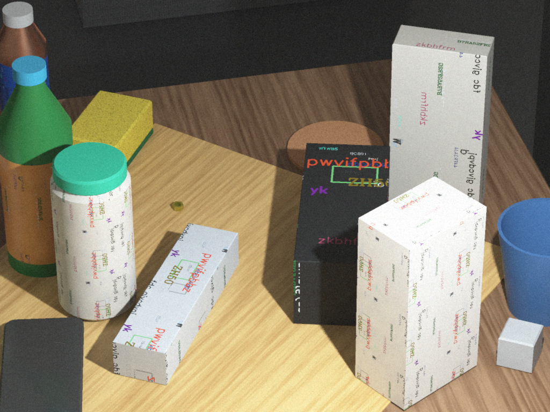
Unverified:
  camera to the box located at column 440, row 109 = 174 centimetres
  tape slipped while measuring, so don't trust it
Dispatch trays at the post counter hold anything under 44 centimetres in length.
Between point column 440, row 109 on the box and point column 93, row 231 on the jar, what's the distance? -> About 36 centimetres.
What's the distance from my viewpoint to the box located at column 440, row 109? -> Around 208 centimetres.
